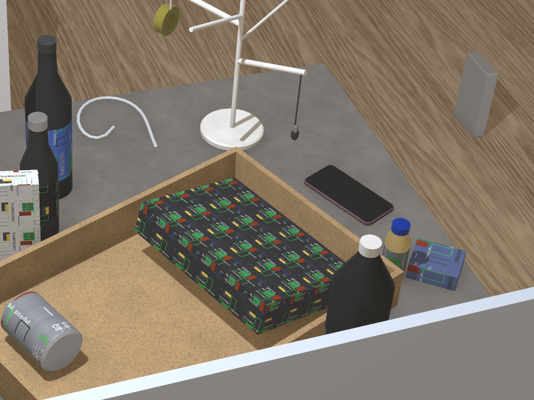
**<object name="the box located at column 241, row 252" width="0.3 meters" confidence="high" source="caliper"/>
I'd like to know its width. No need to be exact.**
0.3 meters.

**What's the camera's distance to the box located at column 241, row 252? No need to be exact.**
2 meters.

